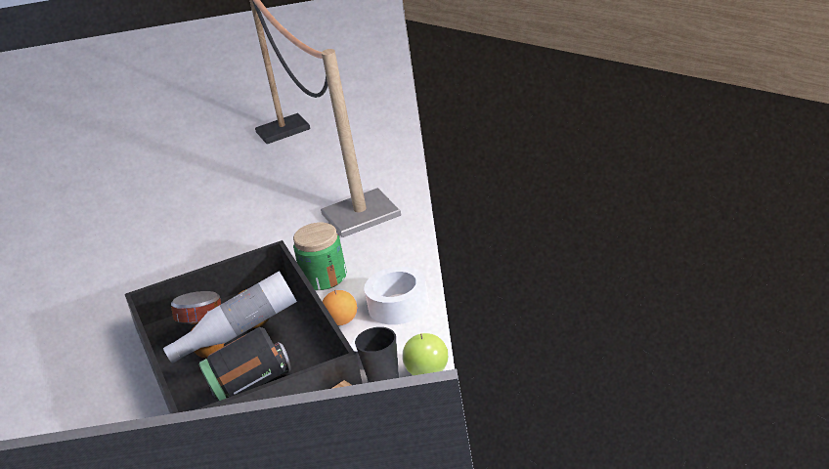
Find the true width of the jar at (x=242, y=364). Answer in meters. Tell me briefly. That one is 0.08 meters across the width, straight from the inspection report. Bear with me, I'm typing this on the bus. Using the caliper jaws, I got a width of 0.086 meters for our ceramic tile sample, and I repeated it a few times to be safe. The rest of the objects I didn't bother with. 0.08 meters
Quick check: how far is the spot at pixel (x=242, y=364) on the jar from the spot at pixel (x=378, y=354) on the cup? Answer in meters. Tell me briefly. Straight line: 0.22 meters.
